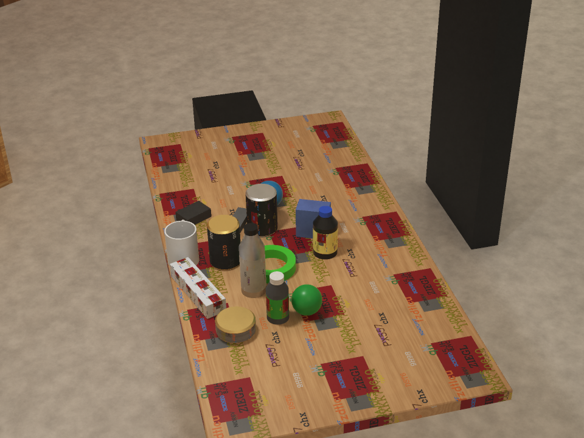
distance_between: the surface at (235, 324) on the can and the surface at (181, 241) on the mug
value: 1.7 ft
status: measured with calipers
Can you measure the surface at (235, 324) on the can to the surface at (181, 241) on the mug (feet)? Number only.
1.7
